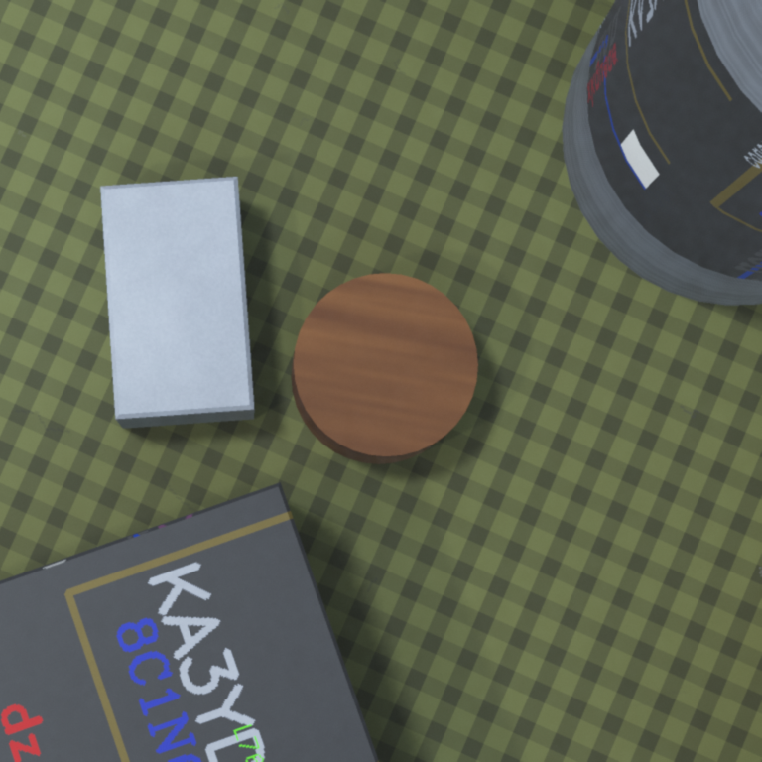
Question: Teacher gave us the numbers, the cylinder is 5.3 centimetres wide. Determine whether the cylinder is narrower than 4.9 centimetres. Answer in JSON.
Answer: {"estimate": false}

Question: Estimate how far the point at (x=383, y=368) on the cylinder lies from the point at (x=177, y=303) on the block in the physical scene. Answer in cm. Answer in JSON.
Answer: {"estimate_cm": 5.9}

